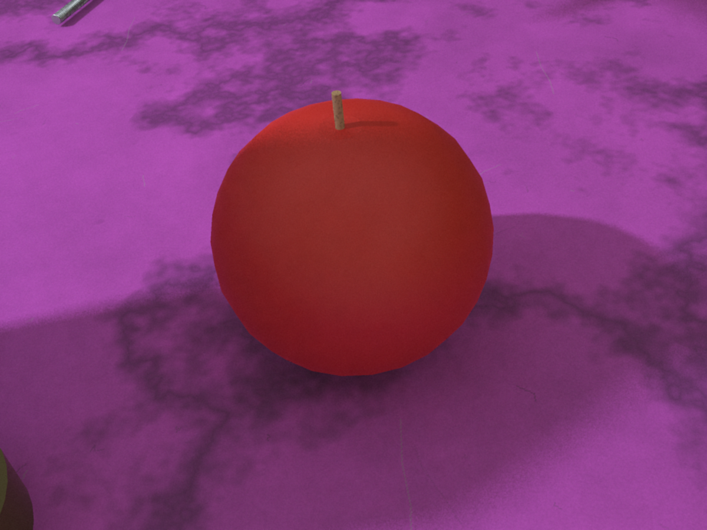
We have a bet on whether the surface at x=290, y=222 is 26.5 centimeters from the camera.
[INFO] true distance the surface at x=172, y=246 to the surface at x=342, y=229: 12.1 centimeters
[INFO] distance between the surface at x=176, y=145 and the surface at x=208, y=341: 12 centimeters
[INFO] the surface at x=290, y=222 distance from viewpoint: 19.8 centimeters
